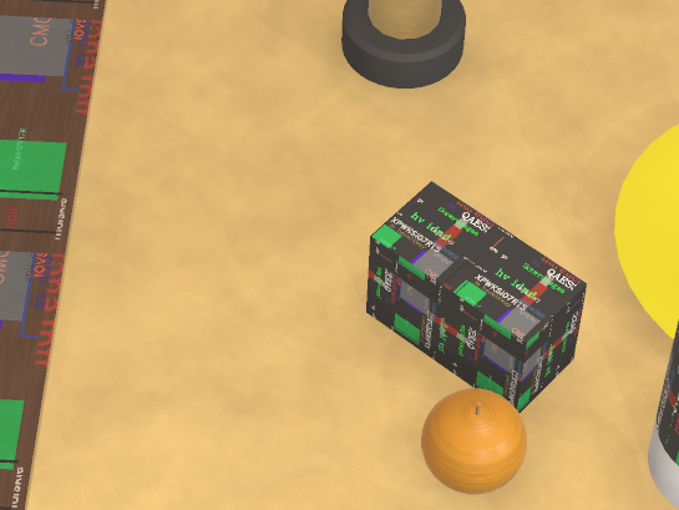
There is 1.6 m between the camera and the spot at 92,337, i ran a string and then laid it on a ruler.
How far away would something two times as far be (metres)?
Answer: 3.2 m
